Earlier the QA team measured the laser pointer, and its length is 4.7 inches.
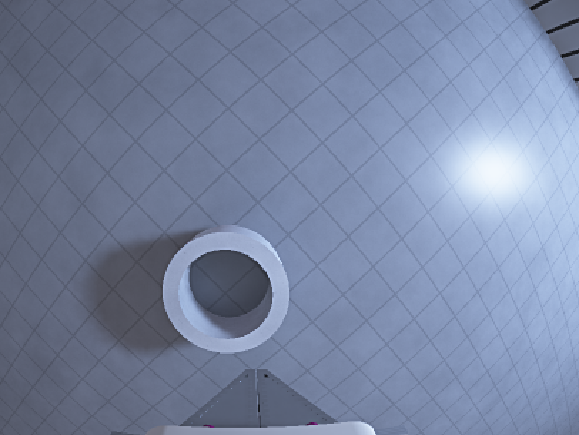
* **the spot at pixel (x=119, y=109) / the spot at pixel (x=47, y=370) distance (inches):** 12.2
